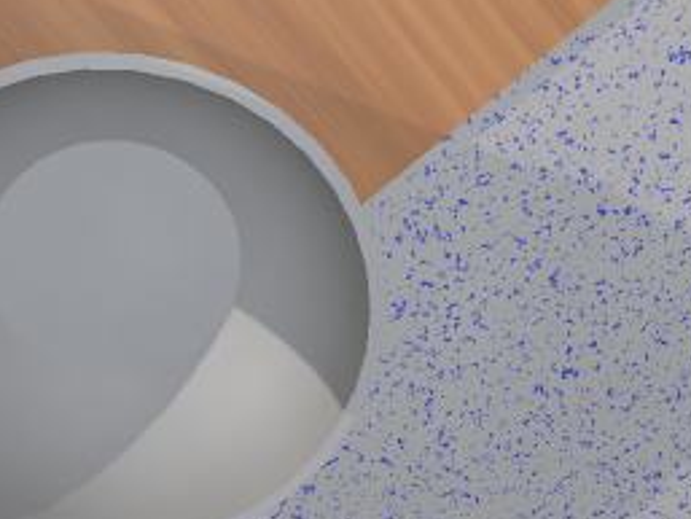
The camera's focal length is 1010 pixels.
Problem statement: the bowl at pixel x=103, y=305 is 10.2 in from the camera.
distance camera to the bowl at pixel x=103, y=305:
10.2 in.
